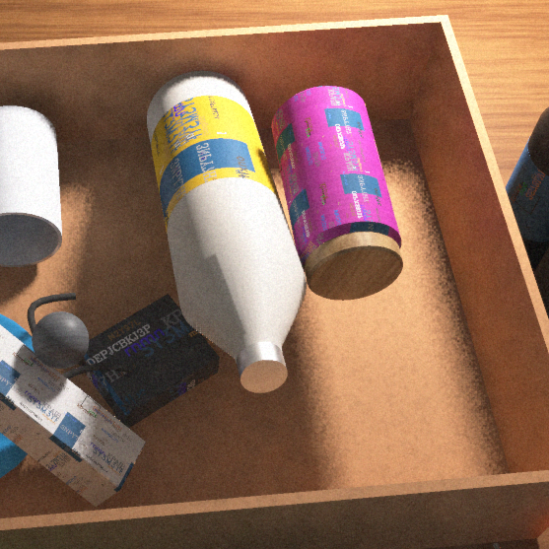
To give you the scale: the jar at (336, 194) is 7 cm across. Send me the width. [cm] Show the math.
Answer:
Actual span ≈ 7.0 cm (your figure)
There's nothing to calculate: the width is 7.0 cm.
